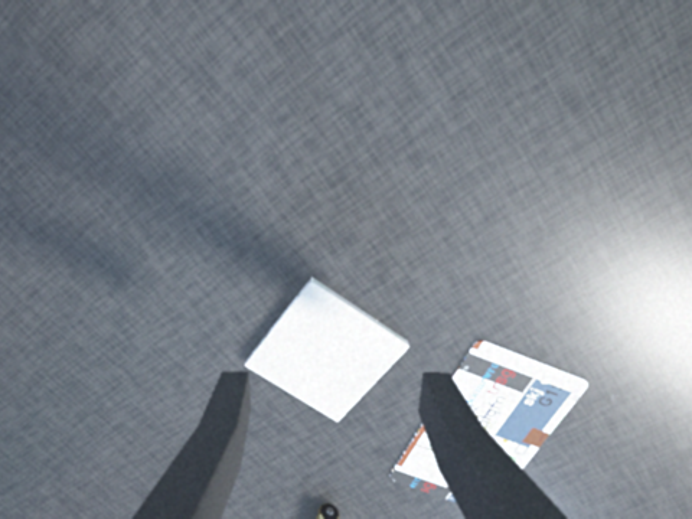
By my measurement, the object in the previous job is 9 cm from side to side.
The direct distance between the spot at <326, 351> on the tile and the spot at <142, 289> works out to 8 cm.
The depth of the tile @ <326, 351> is 19 cm.
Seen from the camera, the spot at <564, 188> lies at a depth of 17 cm.
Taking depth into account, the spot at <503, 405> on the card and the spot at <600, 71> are 14 cm apart.
